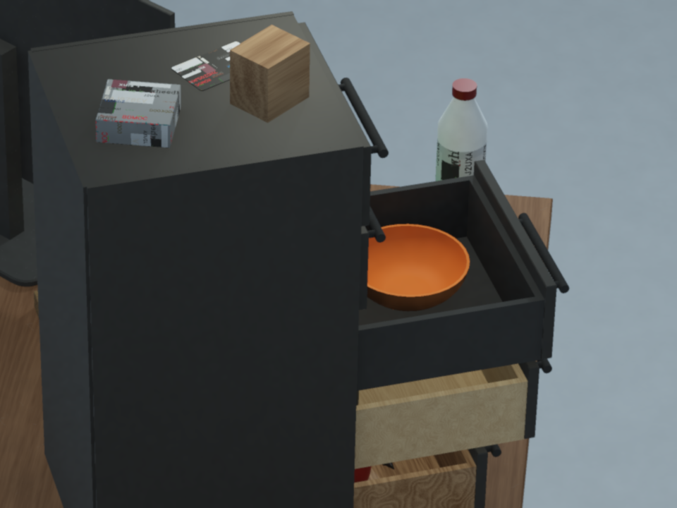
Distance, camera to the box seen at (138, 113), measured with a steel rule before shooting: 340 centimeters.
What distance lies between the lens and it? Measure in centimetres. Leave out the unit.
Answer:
340
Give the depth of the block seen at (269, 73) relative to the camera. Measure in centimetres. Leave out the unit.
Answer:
341
